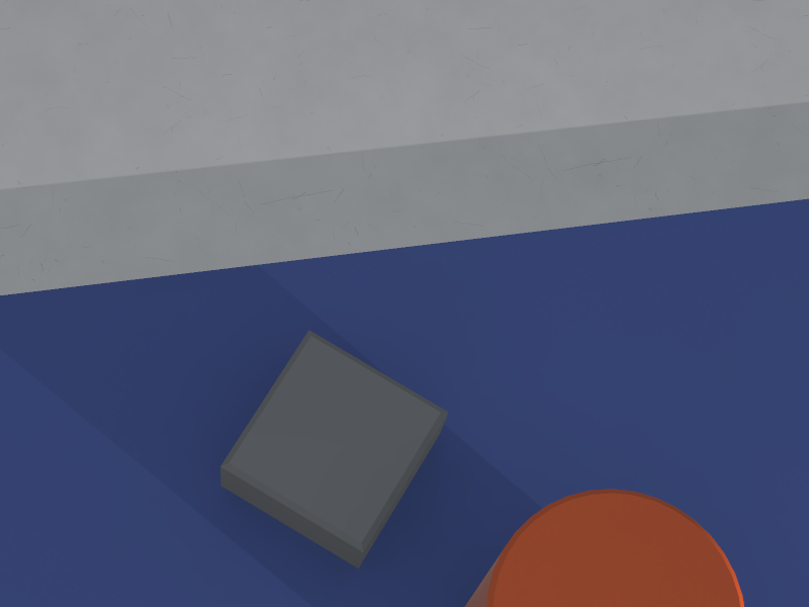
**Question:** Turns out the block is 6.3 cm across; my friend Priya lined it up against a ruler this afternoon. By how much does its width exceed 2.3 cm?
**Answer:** 4 cm

